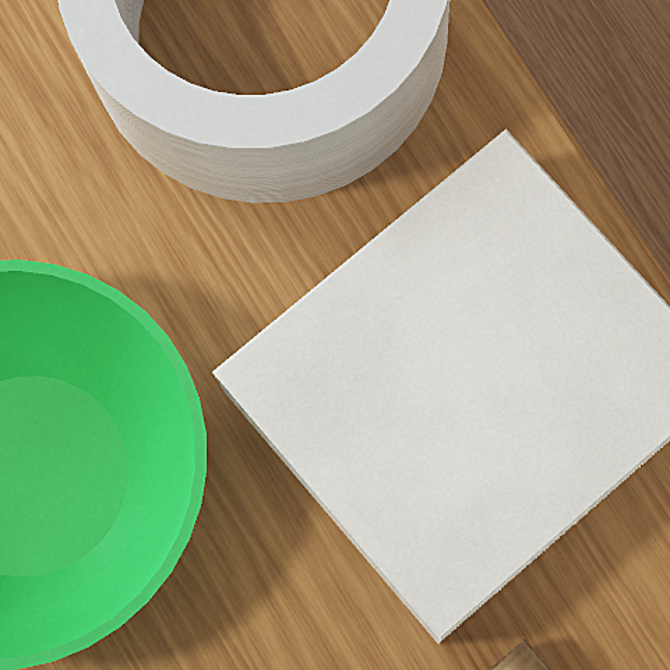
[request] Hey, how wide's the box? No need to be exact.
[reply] I'd put it at 4 in.
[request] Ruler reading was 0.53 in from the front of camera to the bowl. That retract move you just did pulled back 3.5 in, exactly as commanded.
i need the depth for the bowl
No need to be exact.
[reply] I think there's been a mix-up: it looks like 17 in, not 0.53 in.
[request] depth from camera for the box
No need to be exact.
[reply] Estimated at 16 in.
